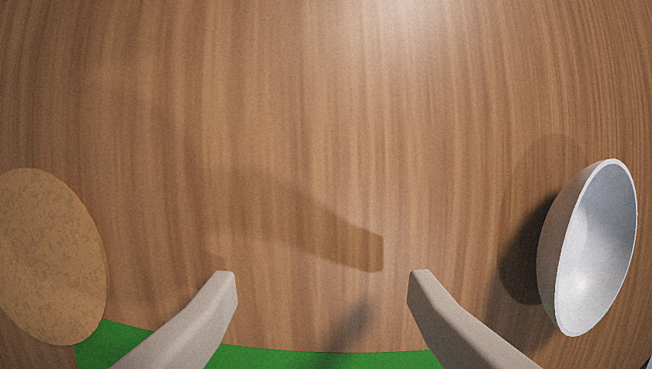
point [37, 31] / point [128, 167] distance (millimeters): 92
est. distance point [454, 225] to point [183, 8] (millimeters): 164
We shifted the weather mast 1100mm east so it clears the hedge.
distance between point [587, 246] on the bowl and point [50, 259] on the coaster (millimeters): 328
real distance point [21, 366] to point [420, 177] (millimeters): 256
